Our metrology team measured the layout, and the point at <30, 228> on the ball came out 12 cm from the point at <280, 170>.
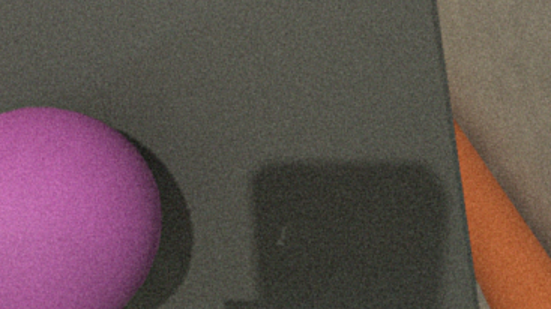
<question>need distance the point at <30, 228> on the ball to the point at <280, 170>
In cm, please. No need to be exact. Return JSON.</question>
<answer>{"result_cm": 12}</answer>
